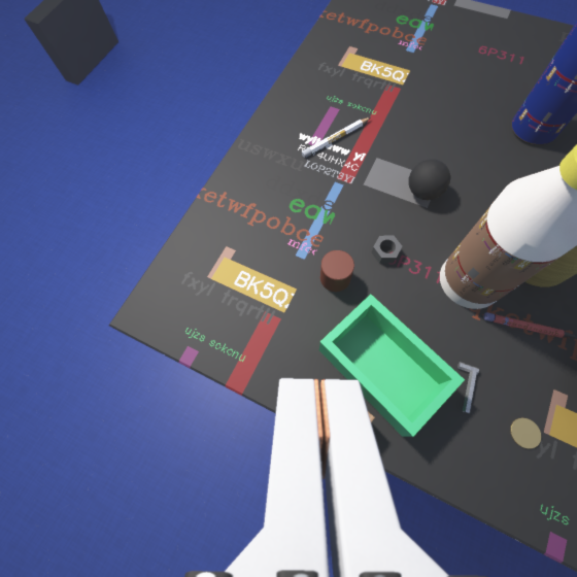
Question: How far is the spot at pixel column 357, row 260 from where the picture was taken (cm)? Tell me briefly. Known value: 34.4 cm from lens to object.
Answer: It's 34.4 cm away.

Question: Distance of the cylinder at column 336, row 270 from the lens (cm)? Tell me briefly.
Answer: The depth is 30.9 cm.

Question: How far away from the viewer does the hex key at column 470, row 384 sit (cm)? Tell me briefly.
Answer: The camera is 29.4 cm from the hex key at column 470, row 384.

